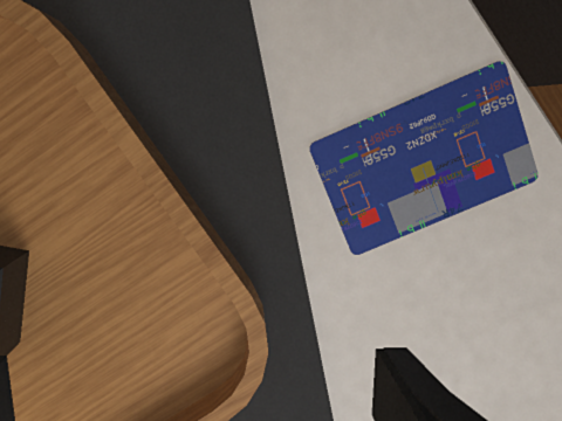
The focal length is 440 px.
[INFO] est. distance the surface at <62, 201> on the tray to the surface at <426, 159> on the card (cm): 15
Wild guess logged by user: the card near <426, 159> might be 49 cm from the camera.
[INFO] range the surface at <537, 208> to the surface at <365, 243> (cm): 8
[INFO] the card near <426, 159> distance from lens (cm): 19
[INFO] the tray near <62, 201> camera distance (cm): 18
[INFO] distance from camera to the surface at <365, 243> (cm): 20
